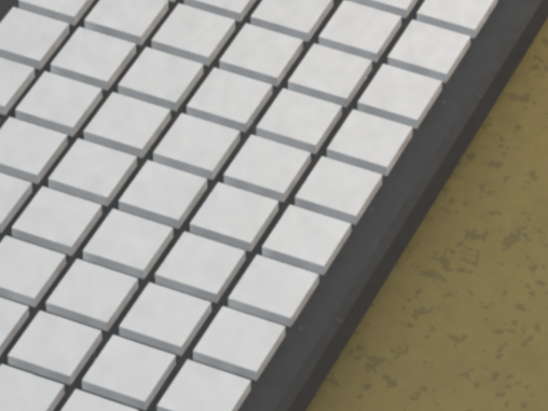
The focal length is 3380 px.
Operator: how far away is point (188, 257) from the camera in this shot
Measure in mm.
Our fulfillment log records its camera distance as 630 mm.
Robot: 630 millimeters
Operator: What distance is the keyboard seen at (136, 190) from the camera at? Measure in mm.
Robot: ~643 millimeters
